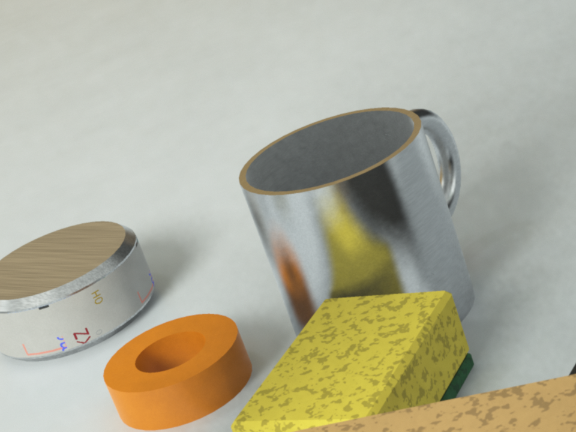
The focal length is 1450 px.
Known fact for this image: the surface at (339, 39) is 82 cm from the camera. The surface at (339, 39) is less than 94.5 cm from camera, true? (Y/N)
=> Y.
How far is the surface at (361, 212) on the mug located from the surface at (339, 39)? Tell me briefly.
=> 38 cm
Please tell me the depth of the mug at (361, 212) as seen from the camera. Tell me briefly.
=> 45.3 cm from the camera.
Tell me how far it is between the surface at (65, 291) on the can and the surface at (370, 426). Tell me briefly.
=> 26 cm
